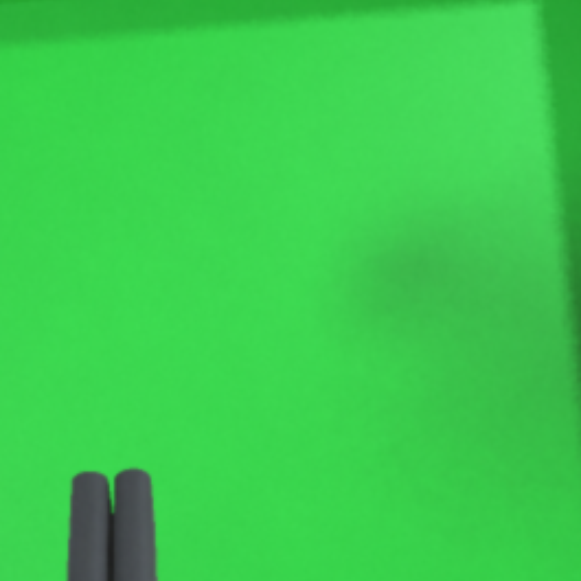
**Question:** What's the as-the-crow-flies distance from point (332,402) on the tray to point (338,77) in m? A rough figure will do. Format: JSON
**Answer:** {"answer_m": 0.08}

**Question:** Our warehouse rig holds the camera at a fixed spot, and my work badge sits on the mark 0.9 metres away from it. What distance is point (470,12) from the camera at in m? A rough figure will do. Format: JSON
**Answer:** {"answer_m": 0.23}

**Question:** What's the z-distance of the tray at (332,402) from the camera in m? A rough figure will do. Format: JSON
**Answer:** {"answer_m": 0.21}

